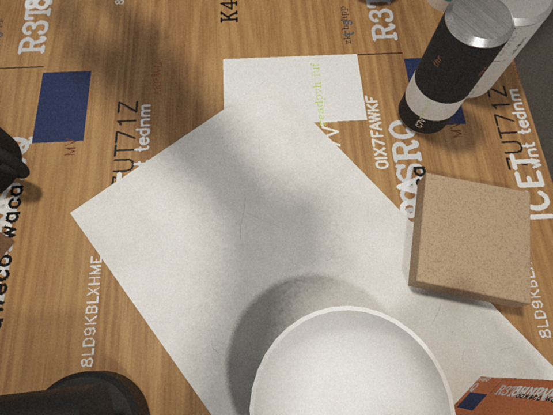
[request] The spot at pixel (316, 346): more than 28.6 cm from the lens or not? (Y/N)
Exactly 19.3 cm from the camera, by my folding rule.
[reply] N
